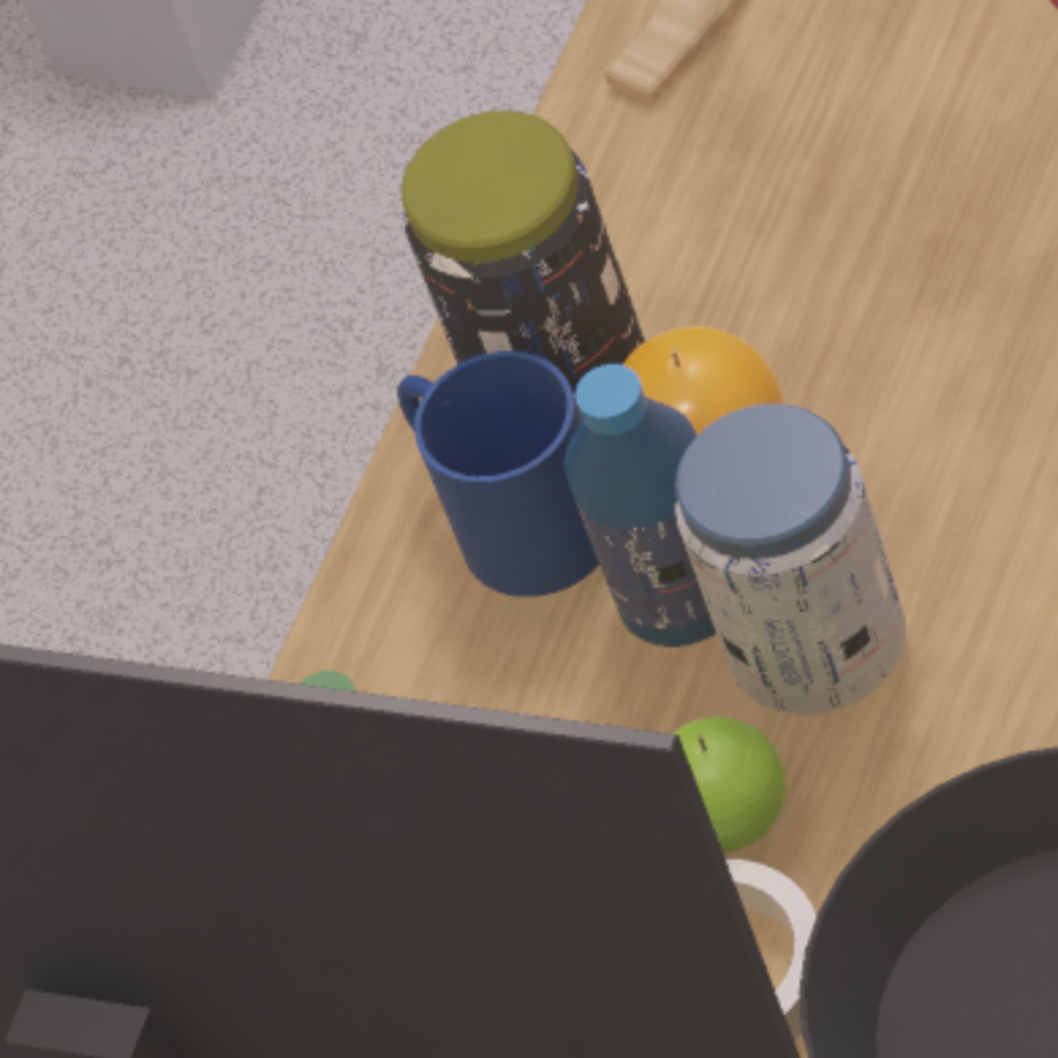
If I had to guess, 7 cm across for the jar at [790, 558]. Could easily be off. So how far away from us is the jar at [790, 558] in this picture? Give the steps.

Actual span ≈ 8.3 cm
Edge pixels: (702, 588), (877, 529)
Span in pixels = √((877 − 702)² + (588 − 529)²) = 185 px
Focal length ≈ 5710 px
Distance = focal length × actual span ÷ span in pixels = 5710 × 8.3 ÷ 185 = 256.2 cm
